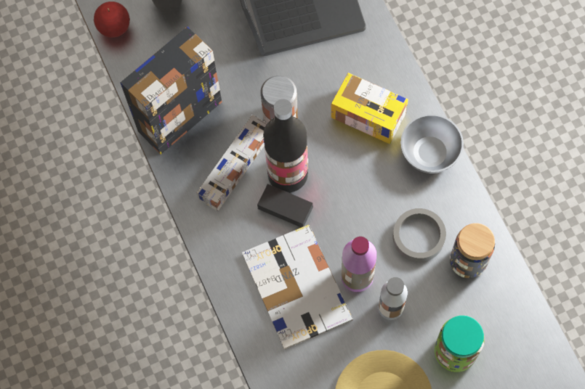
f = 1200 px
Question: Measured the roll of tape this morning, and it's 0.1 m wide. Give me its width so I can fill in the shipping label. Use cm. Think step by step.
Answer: Real size = 10.0 cm (your figure)
No estimate is needed, so the answer is 10.0 cm.
